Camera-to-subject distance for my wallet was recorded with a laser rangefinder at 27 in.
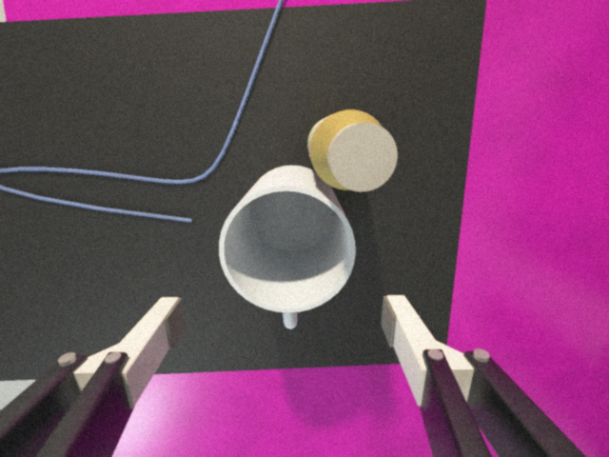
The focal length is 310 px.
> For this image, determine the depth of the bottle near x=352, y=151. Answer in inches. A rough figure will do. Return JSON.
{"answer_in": 5}
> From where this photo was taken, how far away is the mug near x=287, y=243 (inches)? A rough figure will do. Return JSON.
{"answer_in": 12}
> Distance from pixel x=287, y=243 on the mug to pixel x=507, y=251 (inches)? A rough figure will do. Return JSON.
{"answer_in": 9}
